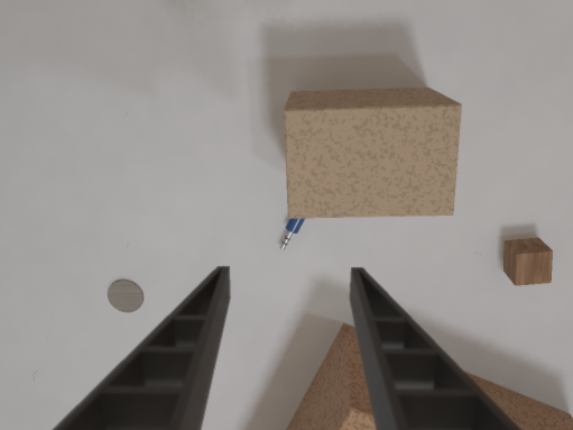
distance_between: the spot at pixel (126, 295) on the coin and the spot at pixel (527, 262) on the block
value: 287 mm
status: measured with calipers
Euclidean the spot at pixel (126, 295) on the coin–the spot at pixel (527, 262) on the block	287 mm
